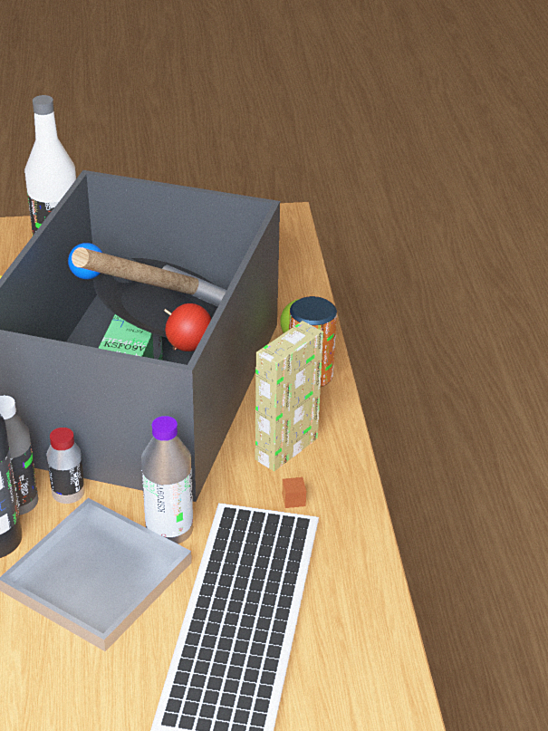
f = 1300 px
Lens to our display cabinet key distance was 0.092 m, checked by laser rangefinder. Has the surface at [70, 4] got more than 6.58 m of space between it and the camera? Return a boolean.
false
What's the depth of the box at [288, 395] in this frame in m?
Approximately 1.68 m.
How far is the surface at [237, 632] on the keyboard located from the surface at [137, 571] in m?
Straight line: 0.17 m.
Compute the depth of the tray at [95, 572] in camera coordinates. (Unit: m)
I'd say 1.59 m.
